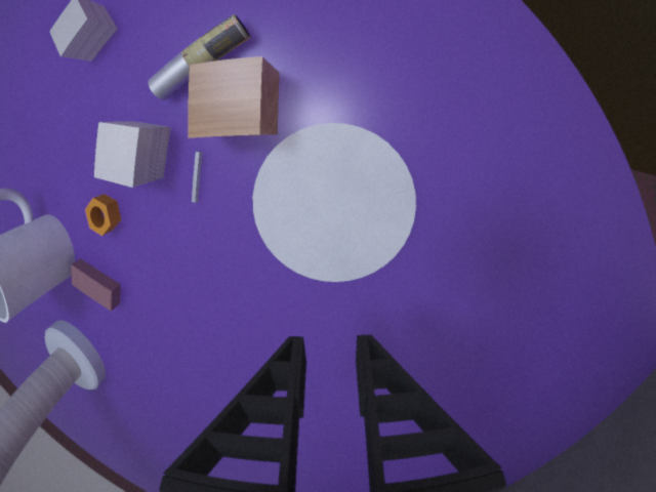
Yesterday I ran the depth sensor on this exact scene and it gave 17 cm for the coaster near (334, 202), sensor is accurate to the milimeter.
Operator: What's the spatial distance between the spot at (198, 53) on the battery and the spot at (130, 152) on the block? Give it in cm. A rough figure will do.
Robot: Approx. 7 cm
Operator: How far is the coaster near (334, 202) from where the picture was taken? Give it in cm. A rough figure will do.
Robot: 17 cm
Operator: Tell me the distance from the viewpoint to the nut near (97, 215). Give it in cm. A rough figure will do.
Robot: Approx. 18 cm
